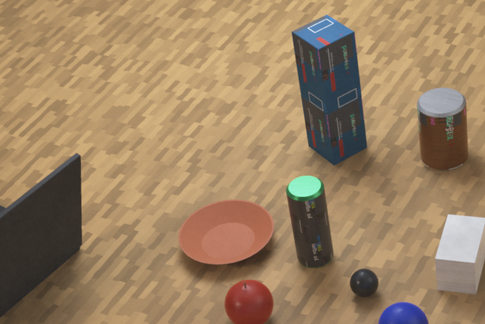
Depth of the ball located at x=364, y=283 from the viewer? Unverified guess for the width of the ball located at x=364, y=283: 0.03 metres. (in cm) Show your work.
Actual size ≈ 3.9 cm
Endpoints: (354, 272), (374, 293)
Size in the image = √((374 - 354)² + (293 - 272)²) = 29 px
Focal length ≈ 1190 px
Distance = focal length · actual size / size in the image = 1190 · 3.9 / 29 = 160.0 cm
